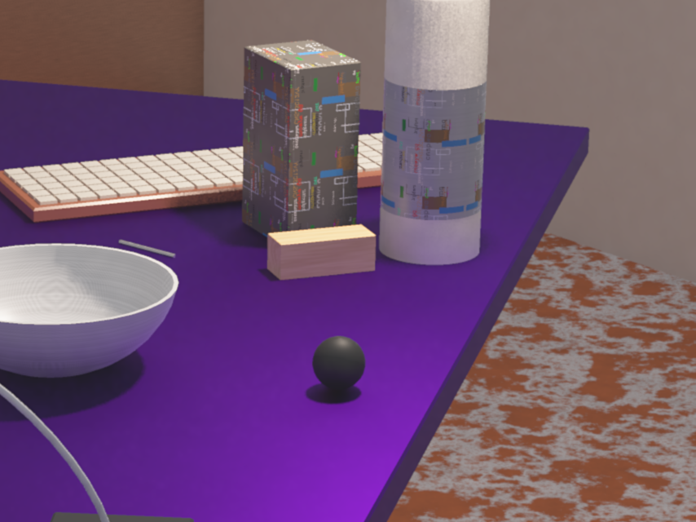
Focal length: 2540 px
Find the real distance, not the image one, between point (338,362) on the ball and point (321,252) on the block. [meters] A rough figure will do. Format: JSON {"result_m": 0.3}
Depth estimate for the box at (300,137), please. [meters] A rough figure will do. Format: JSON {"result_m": 2.2}
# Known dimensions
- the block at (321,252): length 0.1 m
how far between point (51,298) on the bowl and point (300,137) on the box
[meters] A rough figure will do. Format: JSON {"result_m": 0.3}
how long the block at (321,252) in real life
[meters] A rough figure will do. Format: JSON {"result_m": 0.1}
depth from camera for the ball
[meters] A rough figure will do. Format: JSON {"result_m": 2}
